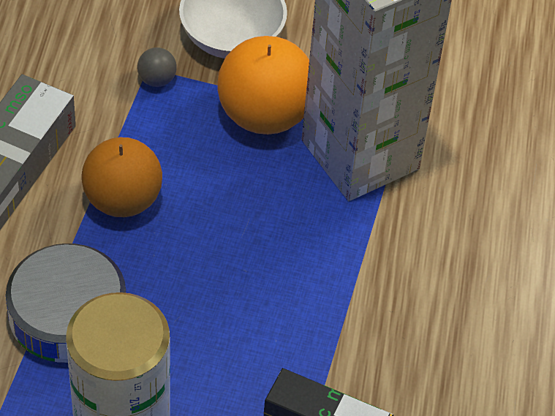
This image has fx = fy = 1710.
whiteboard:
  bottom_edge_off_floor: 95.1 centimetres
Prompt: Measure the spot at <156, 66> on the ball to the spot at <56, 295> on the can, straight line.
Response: 23.1 centimetres or so.

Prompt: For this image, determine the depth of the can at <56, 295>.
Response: Depth: 120.9 centimetres.

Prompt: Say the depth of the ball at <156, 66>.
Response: I'd estimate 135 centimetres.

